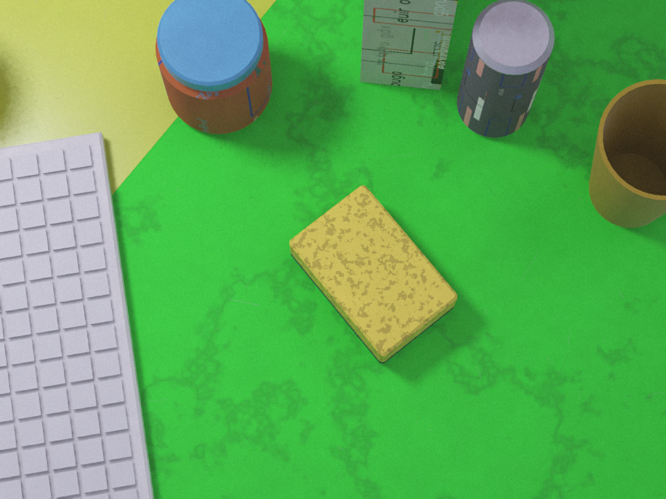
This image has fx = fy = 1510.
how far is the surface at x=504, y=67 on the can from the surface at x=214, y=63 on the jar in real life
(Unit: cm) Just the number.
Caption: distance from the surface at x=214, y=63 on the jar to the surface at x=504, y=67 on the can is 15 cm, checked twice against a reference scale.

15

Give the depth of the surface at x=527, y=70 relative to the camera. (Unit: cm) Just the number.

76

